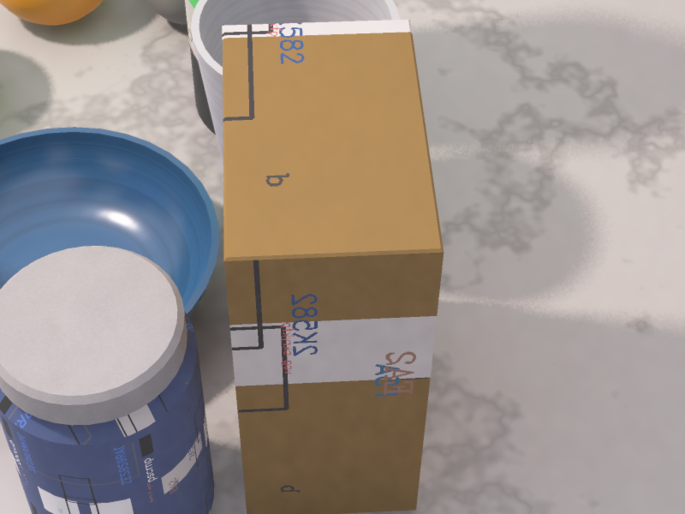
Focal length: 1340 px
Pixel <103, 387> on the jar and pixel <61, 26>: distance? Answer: around 32.6 cm
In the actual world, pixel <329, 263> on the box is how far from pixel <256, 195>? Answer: around 3.2 cm
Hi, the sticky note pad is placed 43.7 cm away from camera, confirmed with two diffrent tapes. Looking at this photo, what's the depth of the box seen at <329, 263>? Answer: around 38.7 cm
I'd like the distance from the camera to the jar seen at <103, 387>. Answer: around 40 cm
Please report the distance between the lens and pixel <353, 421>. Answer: around 45.3 cm
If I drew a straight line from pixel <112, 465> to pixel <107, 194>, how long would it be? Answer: around 19.4 cm
